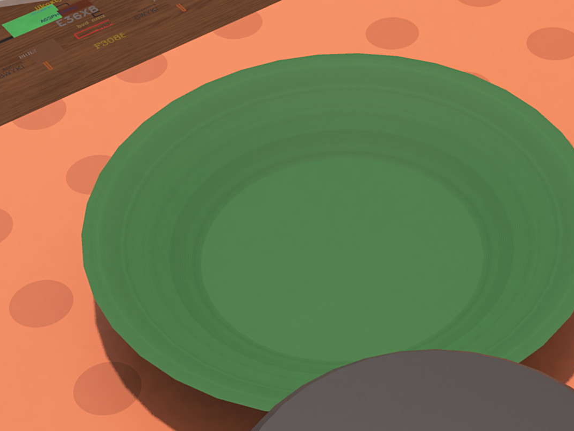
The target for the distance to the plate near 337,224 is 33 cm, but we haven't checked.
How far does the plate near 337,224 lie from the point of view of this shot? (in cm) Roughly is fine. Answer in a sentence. The range from the camera to the plate near 337,224 is 44 cm.
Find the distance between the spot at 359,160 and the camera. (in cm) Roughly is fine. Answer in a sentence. The camera sees the spot at 359,160 at a depth of 46 cm.
